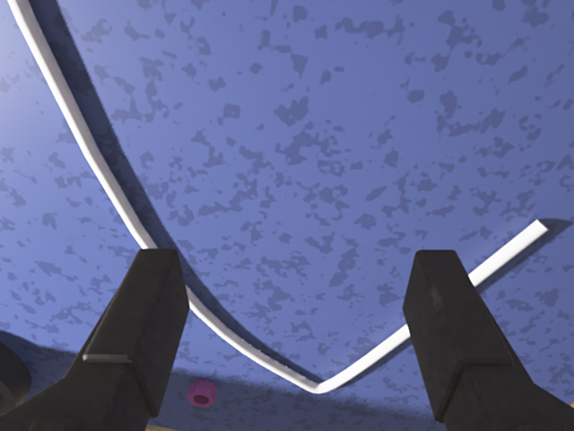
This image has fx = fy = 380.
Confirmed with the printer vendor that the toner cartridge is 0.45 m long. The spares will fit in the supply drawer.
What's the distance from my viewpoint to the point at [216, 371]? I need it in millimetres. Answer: About 242 millimeters
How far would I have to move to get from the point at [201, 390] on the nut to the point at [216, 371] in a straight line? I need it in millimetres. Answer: About 16 millimeters
